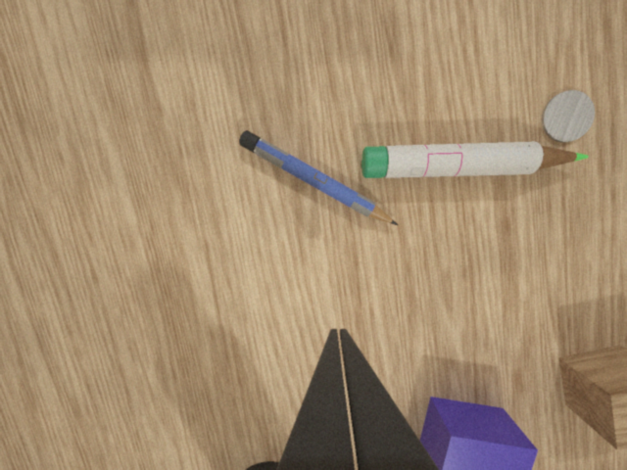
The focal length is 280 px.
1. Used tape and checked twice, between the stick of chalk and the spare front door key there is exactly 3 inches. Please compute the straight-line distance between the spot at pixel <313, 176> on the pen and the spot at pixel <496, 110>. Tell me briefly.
It's about 3.9 inches.
